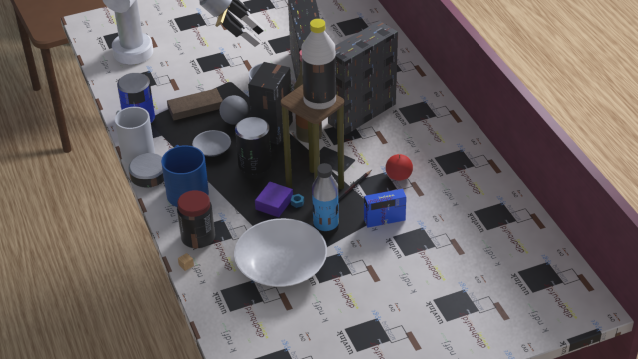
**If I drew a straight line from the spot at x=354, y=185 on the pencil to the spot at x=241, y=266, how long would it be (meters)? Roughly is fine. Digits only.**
0.3

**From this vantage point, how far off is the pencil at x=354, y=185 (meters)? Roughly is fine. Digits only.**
2.5

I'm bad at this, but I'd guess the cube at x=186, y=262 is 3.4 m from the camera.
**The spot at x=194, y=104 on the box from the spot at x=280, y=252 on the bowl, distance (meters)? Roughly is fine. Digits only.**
0.5

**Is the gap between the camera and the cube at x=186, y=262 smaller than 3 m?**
yes

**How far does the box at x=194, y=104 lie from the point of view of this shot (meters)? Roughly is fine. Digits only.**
2.7

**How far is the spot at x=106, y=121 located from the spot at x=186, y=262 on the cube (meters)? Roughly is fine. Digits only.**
0.5

